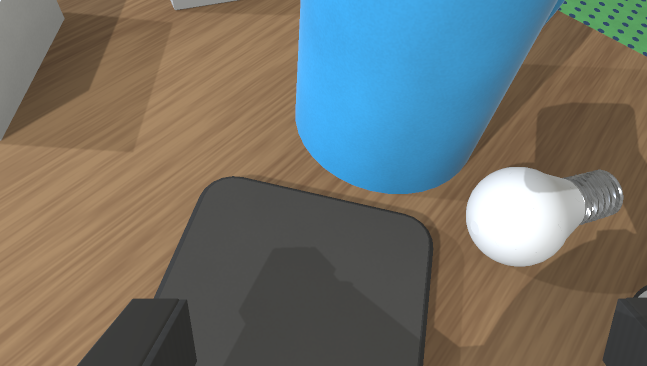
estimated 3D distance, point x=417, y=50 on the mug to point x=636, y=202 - 4.9 inches
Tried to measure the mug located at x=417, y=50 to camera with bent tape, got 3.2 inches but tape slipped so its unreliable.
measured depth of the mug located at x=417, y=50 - 4.5 inches
